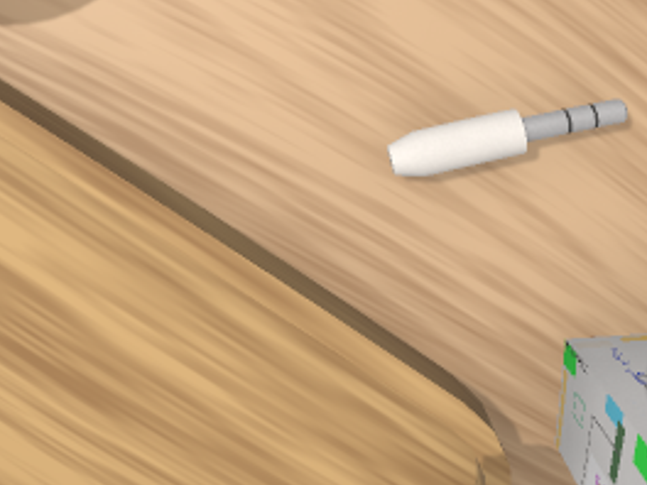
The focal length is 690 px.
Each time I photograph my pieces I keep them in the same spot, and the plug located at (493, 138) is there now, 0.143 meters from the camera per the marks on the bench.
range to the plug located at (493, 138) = 0.143 meters.
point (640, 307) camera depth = 0.164 meters.
